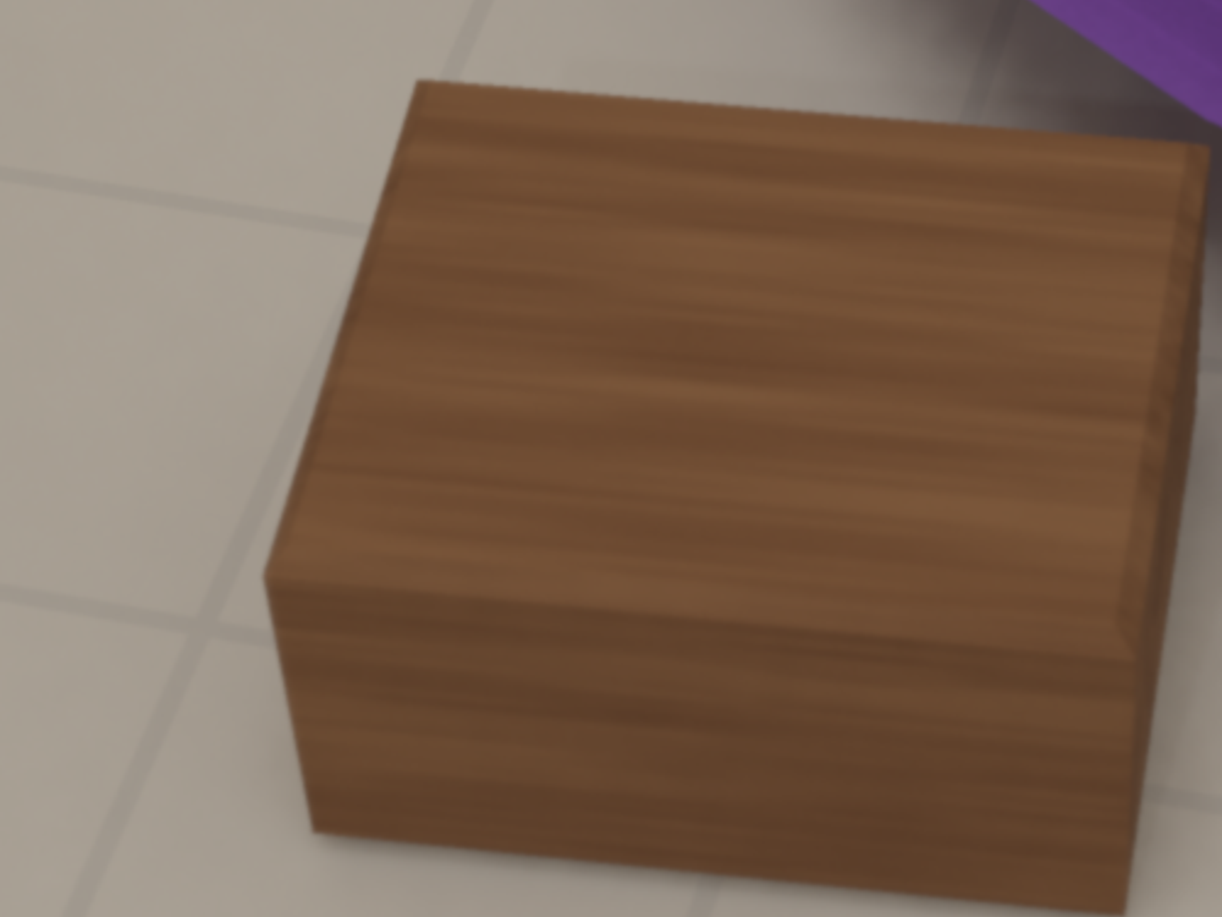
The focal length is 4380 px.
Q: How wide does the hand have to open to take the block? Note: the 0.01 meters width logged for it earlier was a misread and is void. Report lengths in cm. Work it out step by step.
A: Distance ≈ 24.7 cm
Edges: (303, 442), (1178, 532)
Apparent size = √((1178 - 303)² + (532 - 442)²) = 880 px
True size = distance · apparent size / focal length = 24.7 · 880 / 4380 = 5.0 cm
